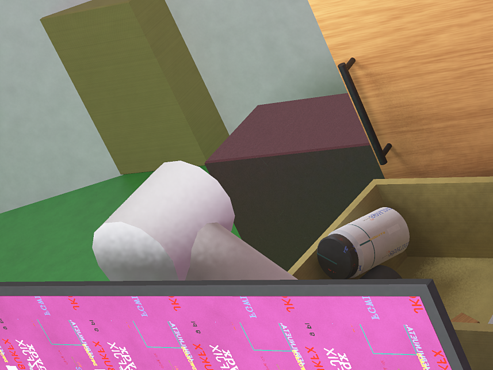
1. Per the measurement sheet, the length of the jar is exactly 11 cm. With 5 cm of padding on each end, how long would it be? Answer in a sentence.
Going by the figure you gave, it's 21 cm.
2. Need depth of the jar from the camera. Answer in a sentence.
The camera is 169 cm from the jar.
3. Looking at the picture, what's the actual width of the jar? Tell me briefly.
5 cm
